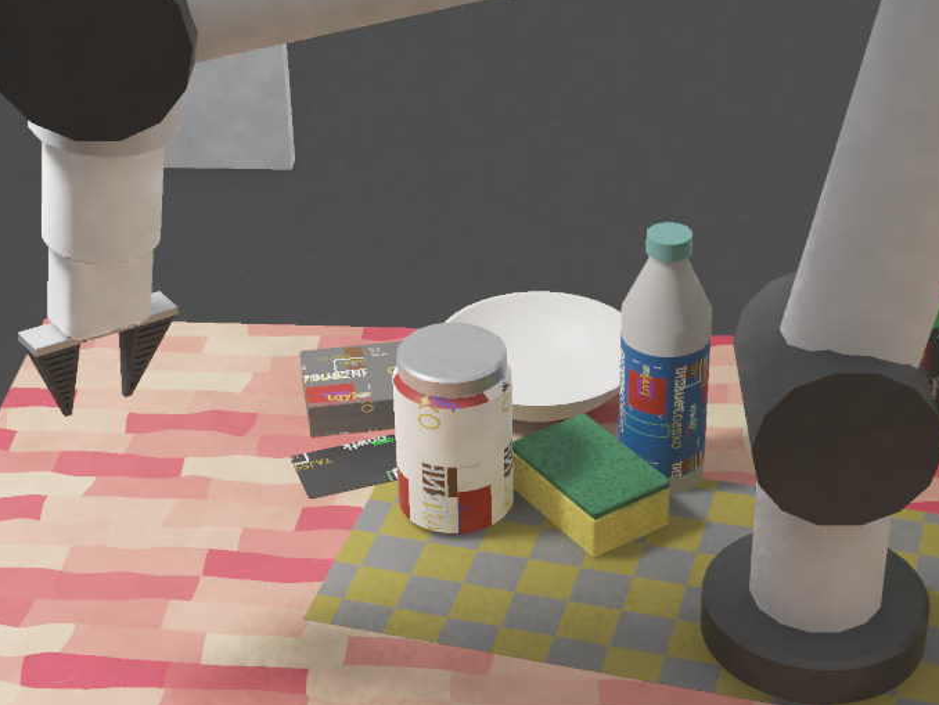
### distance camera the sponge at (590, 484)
1.32m

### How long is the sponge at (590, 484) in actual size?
0.11m

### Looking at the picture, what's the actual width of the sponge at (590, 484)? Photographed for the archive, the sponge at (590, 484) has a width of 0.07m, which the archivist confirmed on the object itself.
0.07m

